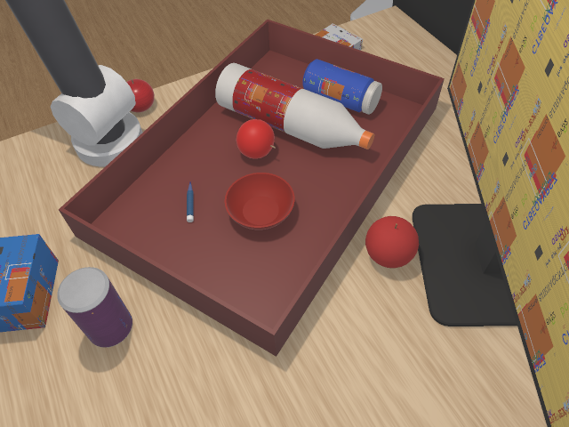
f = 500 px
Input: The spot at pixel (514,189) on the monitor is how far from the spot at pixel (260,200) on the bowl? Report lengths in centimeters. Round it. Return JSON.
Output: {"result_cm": 41}
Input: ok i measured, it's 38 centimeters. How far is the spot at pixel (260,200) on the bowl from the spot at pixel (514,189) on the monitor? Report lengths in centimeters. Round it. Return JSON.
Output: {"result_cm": 38}
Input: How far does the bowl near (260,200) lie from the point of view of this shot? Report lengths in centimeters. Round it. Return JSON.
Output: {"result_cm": 81}
